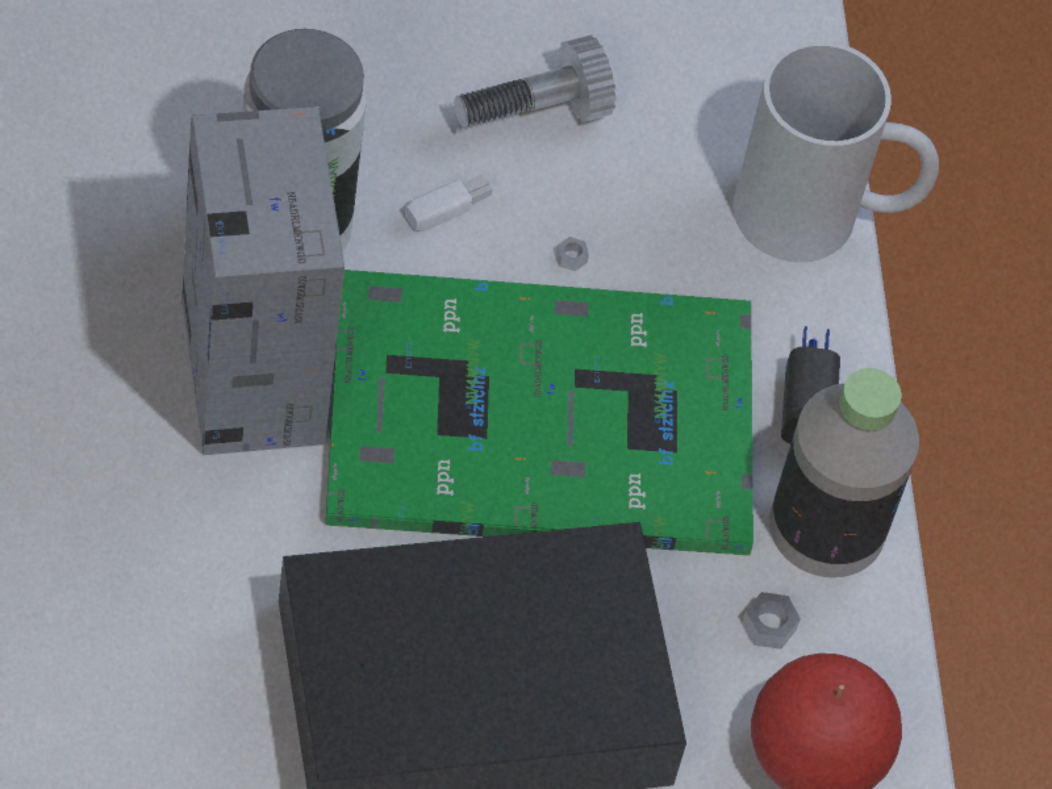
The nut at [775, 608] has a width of 3 cm.
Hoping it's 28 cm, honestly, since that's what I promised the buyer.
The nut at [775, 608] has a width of 3 cm.
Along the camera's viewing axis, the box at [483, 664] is 200 cm out.
